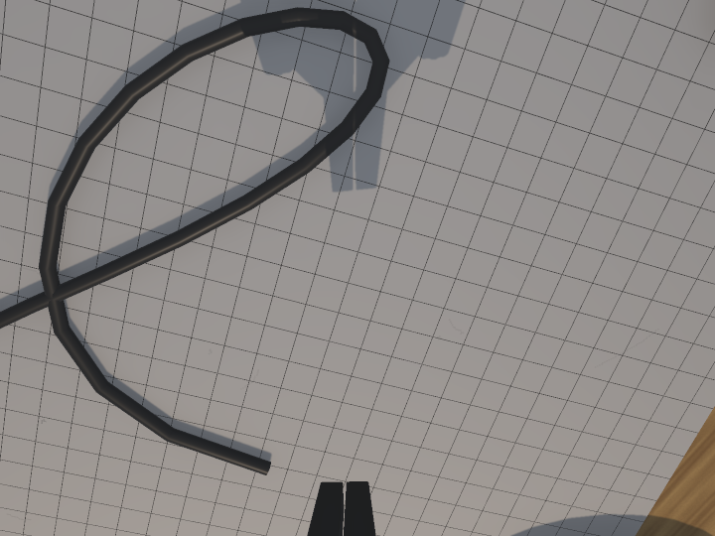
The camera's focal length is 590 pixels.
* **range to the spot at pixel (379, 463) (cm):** 25.2
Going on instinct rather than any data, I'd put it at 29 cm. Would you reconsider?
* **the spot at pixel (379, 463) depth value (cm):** 25.2
